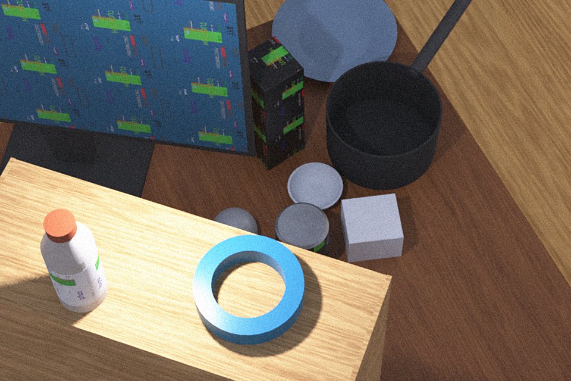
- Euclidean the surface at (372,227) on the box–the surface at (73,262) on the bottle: 0.66 m
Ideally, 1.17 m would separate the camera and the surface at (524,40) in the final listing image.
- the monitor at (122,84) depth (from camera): 1.69 m
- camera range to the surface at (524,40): 2.92 m
